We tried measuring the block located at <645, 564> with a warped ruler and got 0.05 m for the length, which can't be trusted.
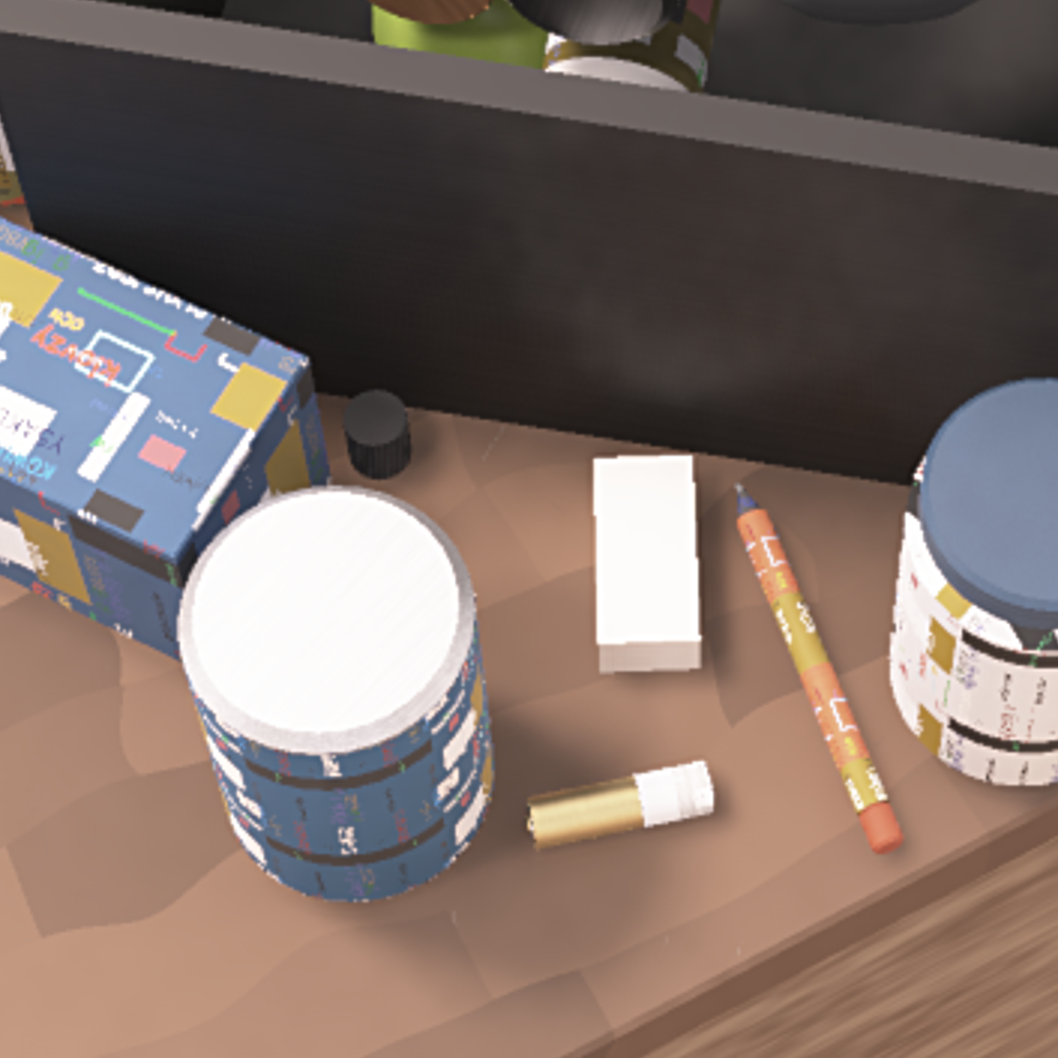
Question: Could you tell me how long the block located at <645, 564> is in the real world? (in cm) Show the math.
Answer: Depth ≈ 99.1 cm
Edges: (644, 456), (649, 669)
Size in the image = √((649 - 644)² + (669 - 456)²) = 213 px
Focal length ≈ 3490 px
True size = depth × size in the image / focal length = 99.1 × 213 / 3490 = 6.0 cm
